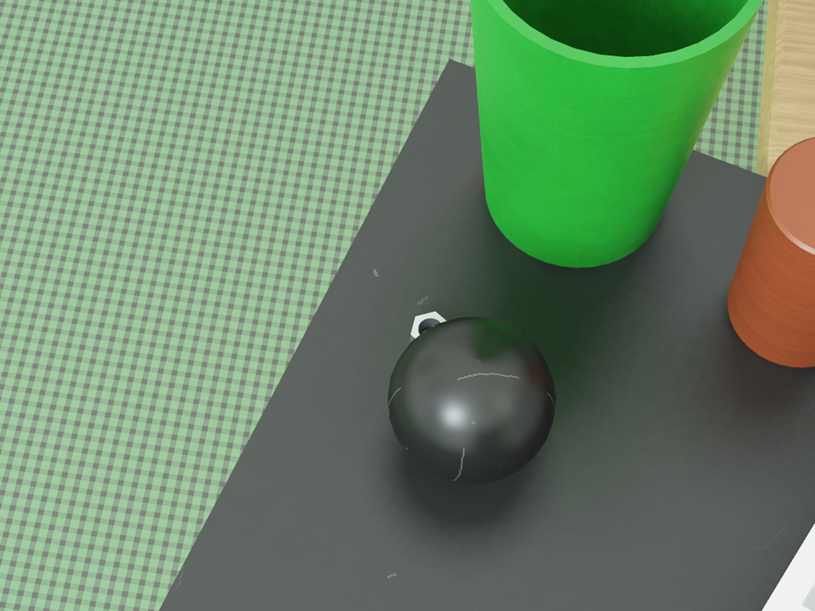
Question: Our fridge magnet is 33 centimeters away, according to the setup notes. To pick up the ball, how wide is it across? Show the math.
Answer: Depth ≈ 50.2 cm
Edge pixels: (388, 389), (554, 411)
Span in the image = √((554 − 388)² + (411 − 389)²) = 167 px
Focal length ≈ 2000 px
Physical span = depth × span in the image ÷ focal length = 50.2 × 167 ÷ 2000 = 4.2 cm
